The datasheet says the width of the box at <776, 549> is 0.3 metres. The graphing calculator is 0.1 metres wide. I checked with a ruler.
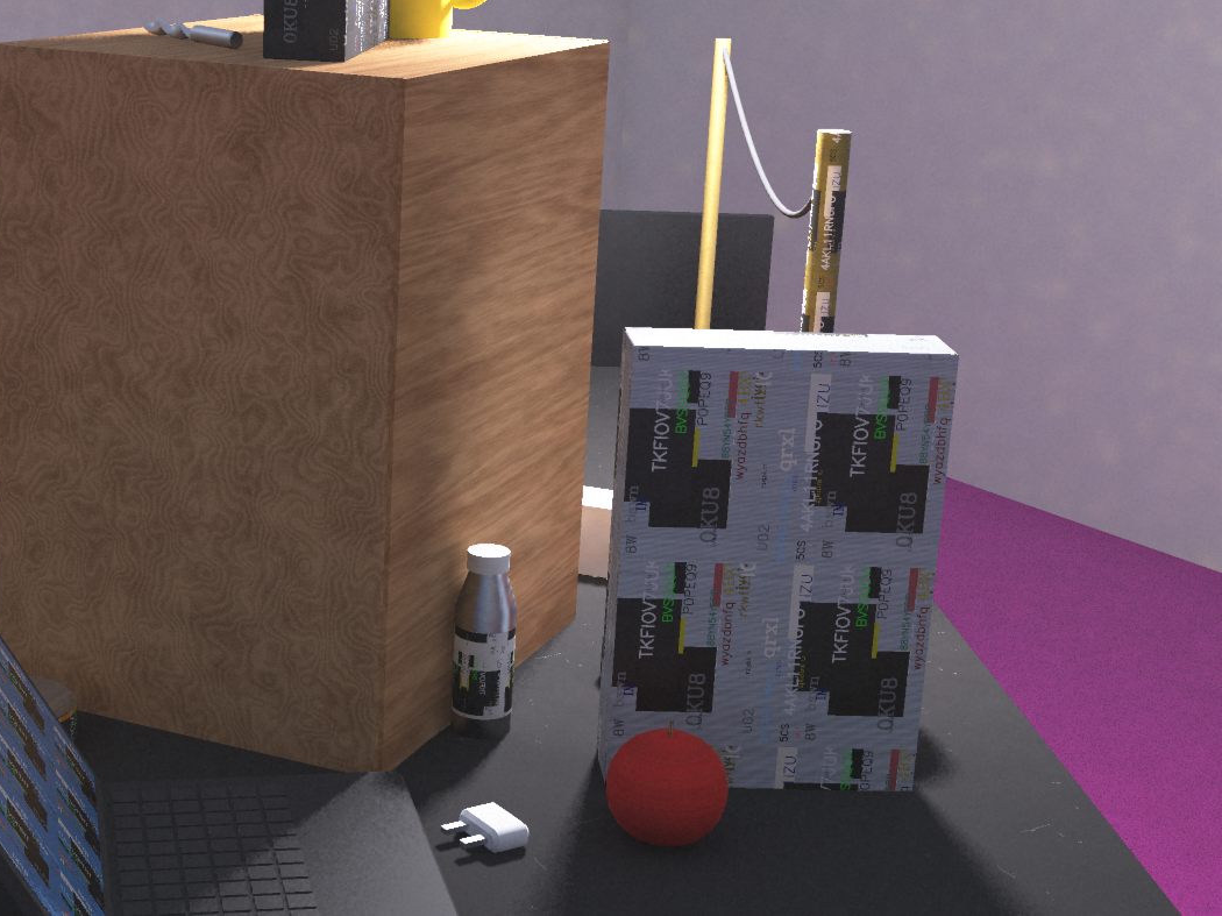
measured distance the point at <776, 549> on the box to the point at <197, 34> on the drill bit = 0.7 metres
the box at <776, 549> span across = 0.3 metres
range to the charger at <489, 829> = 1.9 metres
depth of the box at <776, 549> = 2 metres
